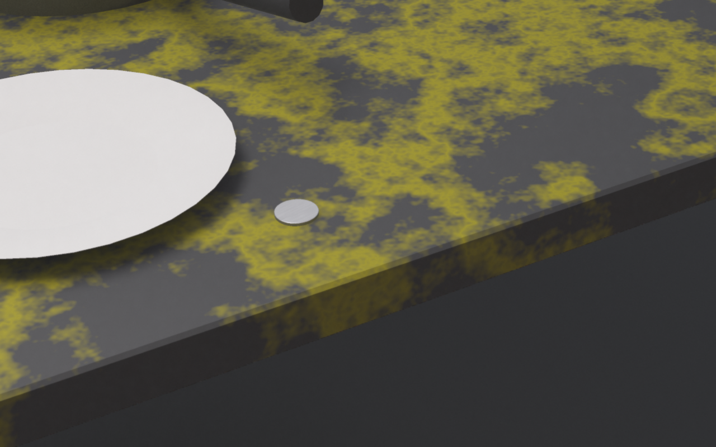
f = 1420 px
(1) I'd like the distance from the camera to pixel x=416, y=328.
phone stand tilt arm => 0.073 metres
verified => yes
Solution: 2.086 metres.
